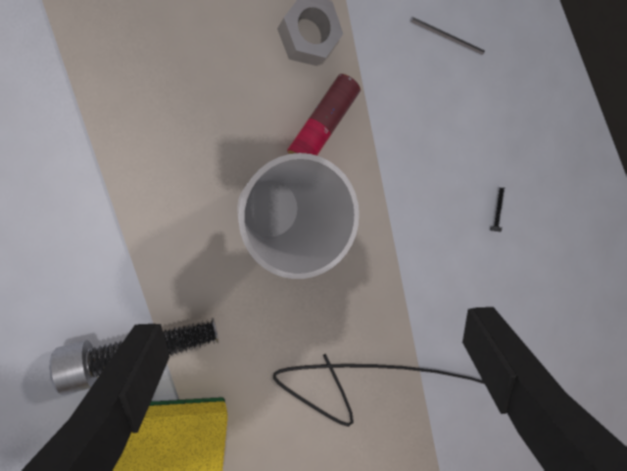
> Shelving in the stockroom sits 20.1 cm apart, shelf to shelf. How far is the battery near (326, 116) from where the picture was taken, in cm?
28 centimetres.
